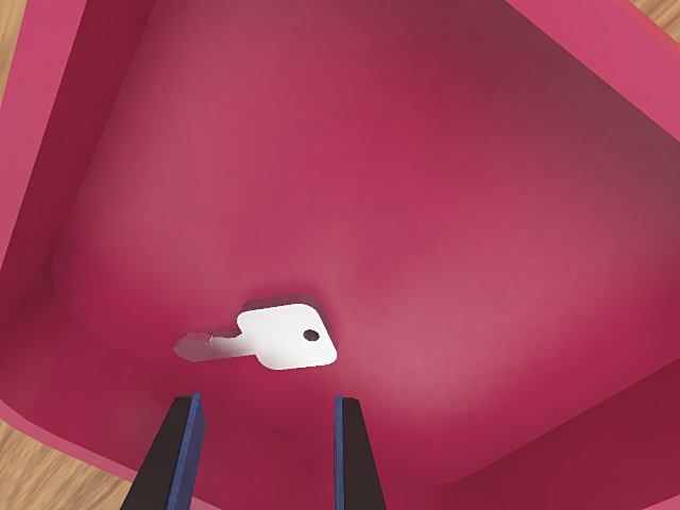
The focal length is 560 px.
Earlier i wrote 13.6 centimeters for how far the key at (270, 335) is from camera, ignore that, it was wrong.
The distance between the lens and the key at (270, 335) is 13.2 centimeters.
